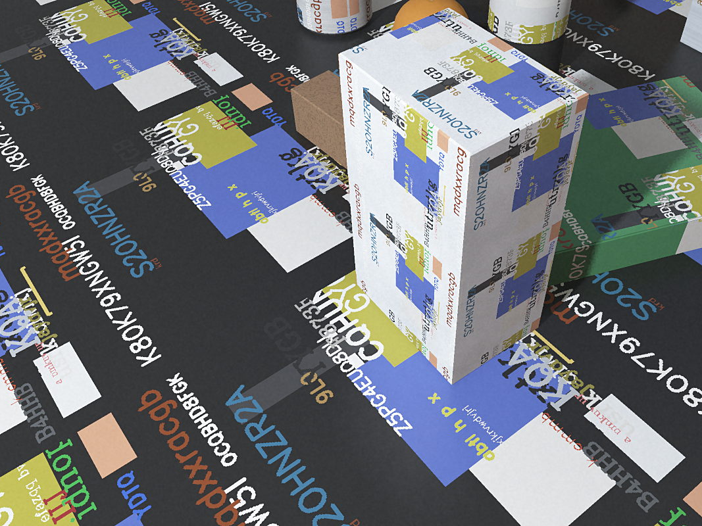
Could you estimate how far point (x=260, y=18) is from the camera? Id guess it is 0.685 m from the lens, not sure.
~0.665 m
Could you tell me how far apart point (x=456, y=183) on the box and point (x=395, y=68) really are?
~0.062 m
